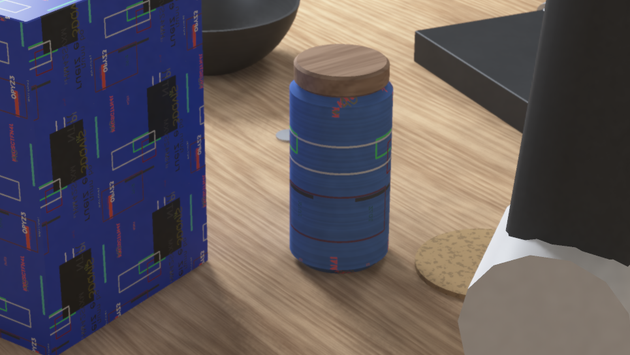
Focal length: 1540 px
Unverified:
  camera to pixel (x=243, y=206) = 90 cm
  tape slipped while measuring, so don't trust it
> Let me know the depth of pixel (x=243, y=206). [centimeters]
about 117 cm
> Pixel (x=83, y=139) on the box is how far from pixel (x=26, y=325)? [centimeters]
about 13 cm
